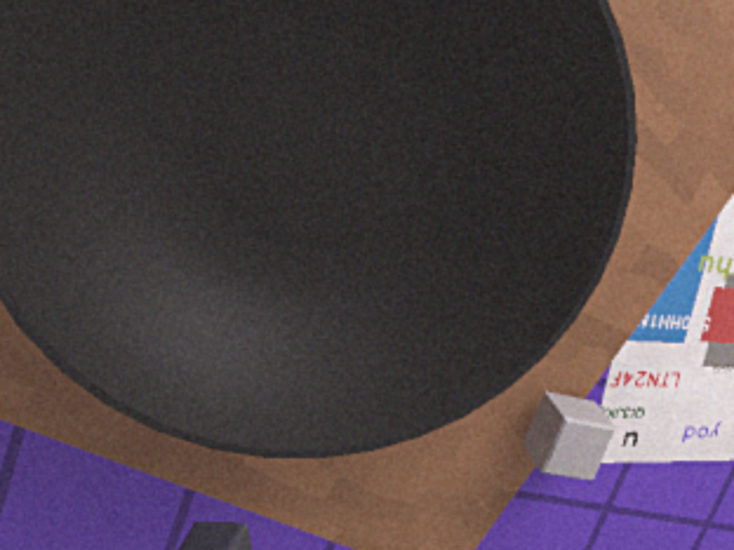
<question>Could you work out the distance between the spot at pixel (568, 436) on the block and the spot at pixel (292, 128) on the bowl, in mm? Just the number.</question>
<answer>156</answer>
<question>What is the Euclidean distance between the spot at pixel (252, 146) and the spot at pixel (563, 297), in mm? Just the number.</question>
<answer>113</answer>
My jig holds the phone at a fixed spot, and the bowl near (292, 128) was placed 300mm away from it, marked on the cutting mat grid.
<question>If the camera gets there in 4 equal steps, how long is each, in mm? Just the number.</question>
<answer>75</answer>
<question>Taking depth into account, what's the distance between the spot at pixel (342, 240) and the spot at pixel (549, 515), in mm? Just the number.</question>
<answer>164</answer>
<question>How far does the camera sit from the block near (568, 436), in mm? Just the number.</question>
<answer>339</answer>
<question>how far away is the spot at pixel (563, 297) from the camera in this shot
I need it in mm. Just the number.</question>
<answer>293</answer>
